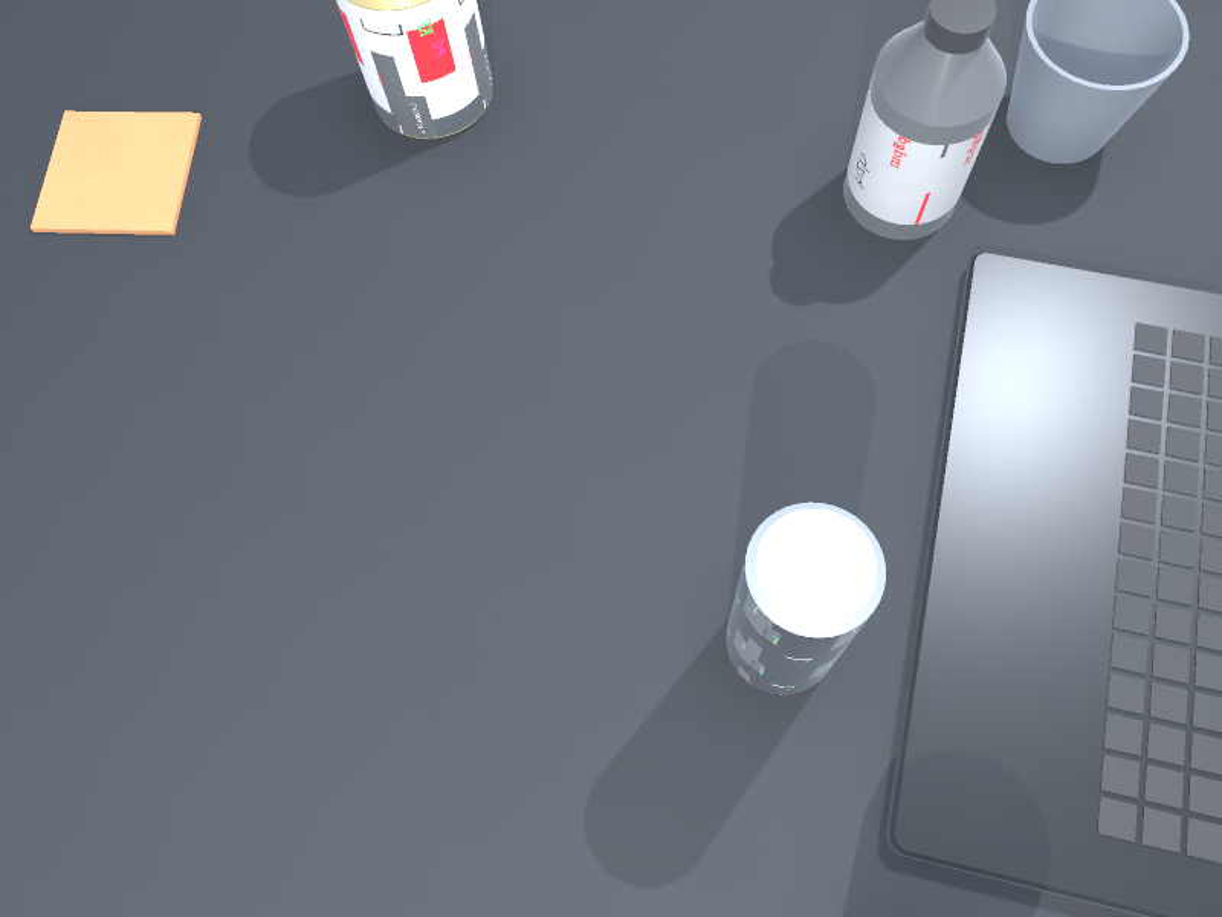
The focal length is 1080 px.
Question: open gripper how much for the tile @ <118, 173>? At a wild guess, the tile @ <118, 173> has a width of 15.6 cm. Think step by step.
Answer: Distance from the camera ≈ 64.6 cm
Endpoints: (47, 171), (188, 174)
Apparent span = √((188 − 47)² + (174 − 171)²) = 141 px
Physical span = distance from the camera × apparent span ÷ focal length = 64.6 × 141 ÷ 1080 = 8.4 cm
